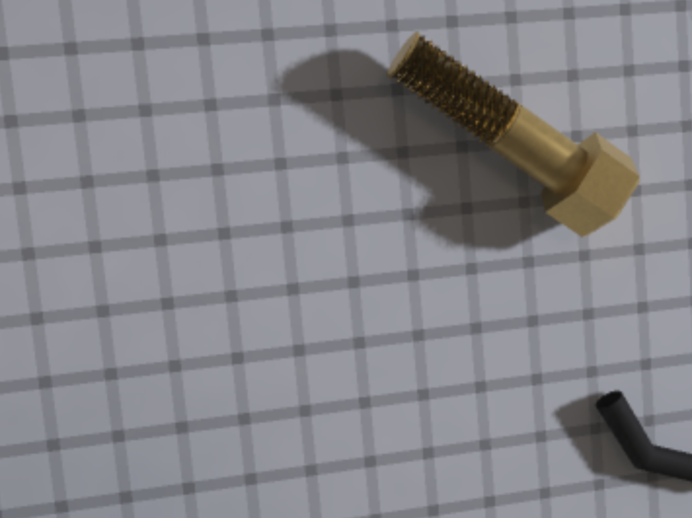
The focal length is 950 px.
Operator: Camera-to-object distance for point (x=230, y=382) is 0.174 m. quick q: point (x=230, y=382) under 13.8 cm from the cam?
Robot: no
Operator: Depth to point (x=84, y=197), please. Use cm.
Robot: 16.7 cm
